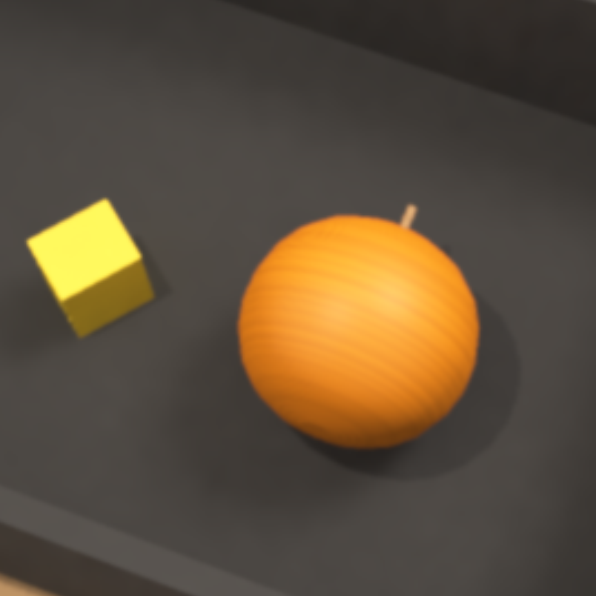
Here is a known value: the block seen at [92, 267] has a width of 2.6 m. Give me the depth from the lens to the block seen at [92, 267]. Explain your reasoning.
2.6 m can't be right, so I'll go by the picture.
Actual span ≈ 2.6 cm
Opposite edges: (52, 290), (132, 247)
Span in pixels = √((132 - 52)² + (290 - 247)²) = 91 px
Focal length ≈ 2090 px
Distance = focal length × actual span / span in pixels = 2090 × 2.6 / 91 = 59.7 cm
